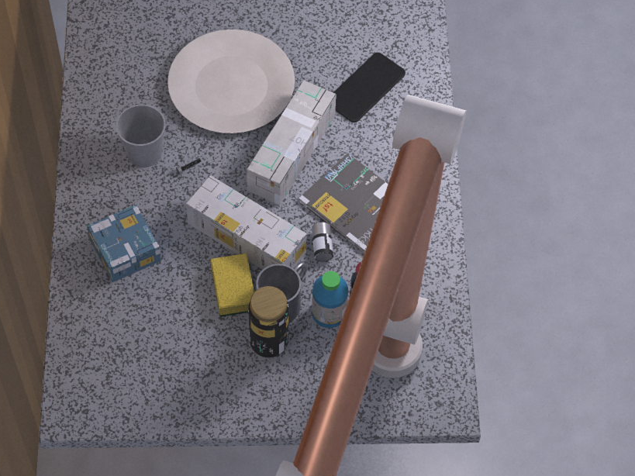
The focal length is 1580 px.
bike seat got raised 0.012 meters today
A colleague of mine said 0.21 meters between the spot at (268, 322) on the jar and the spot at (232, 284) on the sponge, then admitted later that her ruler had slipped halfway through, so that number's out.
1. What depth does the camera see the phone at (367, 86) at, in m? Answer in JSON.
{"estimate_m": 2.94}
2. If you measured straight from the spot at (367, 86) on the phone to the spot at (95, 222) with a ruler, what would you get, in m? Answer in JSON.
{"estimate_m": 0.58}
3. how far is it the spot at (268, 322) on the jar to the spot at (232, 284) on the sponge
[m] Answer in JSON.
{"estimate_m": 0.17}
